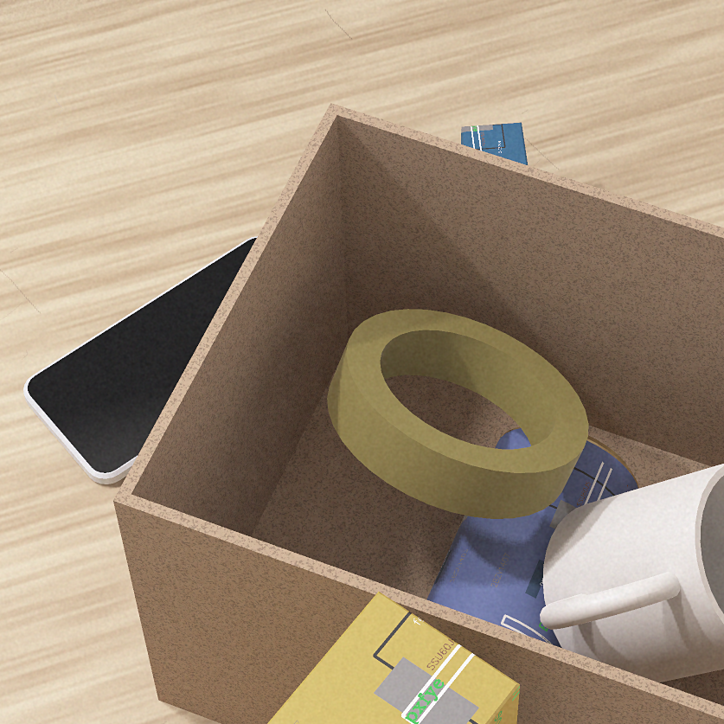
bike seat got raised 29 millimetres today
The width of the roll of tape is 102 millimetres.
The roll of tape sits 894 millimetres from the camera.
